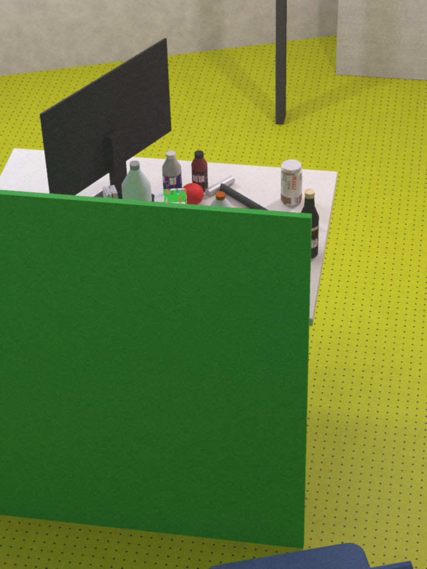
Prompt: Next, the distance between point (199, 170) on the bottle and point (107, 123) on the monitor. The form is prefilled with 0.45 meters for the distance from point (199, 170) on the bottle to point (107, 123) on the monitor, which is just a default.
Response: I get 0.37 meters.

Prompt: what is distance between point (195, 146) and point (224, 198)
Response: That's roughly 1.86 meters.

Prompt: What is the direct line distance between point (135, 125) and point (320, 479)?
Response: They're about 1.3 meters apart.

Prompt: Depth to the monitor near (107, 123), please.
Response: 4.27 meters from the camera.

